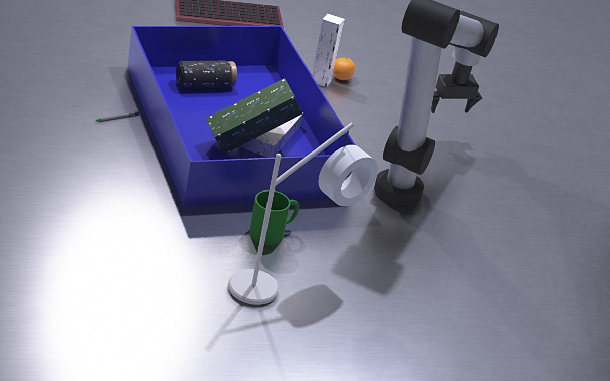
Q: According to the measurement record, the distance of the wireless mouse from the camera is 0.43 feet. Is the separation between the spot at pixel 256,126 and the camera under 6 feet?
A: no
